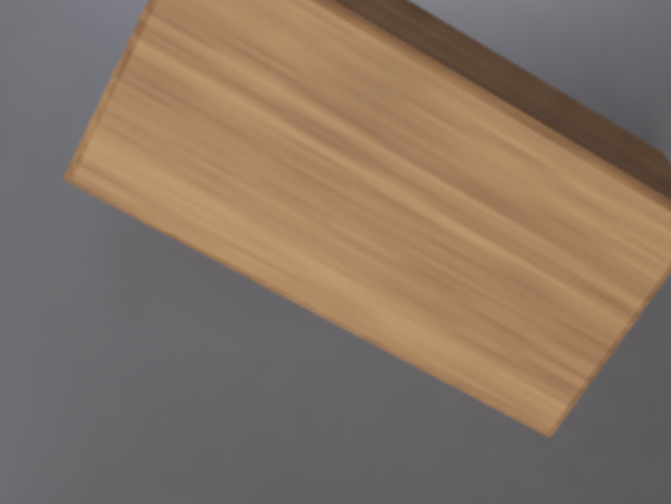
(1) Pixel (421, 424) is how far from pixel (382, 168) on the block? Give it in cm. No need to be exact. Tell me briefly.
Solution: Straight-line distance, pixel (382, 168) on the block to pixel (421, 424): 7 cm.
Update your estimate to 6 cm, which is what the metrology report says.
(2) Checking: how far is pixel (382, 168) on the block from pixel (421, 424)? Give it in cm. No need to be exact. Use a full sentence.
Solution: The direct distance between pixel (382, 168) on the block and pixel (421, 424) works out to 6 cm.
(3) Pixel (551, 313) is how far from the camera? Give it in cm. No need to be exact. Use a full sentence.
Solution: The camera sees pixel (551, 313) at a depth of 15 cm.
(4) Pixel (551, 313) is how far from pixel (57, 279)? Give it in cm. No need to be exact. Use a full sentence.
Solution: A straight line from pixel (57, 279) to pixel (551, 313) would be 8 cm long.
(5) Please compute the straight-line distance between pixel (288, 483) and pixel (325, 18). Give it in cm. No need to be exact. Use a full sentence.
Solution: Between pixel (288, 483) and pixel (325, 18), the distance is 9 cm.
